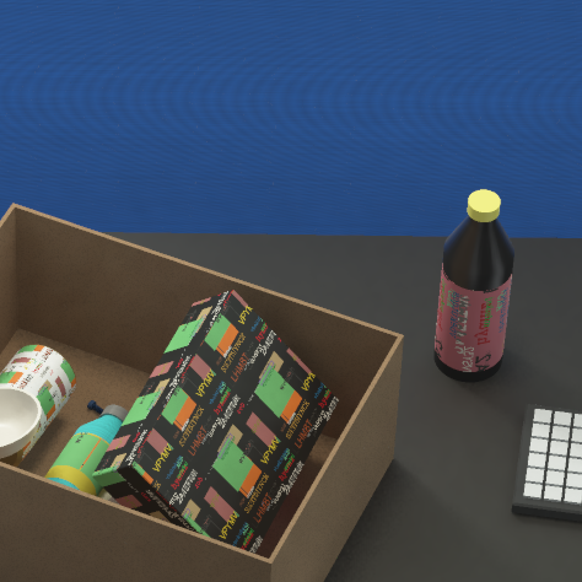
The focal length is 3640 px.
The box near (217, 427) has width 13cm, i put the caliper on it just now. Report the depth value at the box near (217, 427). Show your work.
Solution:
Real span = 13.0 cm (given)
Opposite edges: (148, 381), (300, 470)
Span in the image = √((300 − 148)² + (470 − 381)²) = 176 px
Distance = focal length × real span ÷ span in the image = 3640 × 13.0 ÷ 176 = 268.9 cm
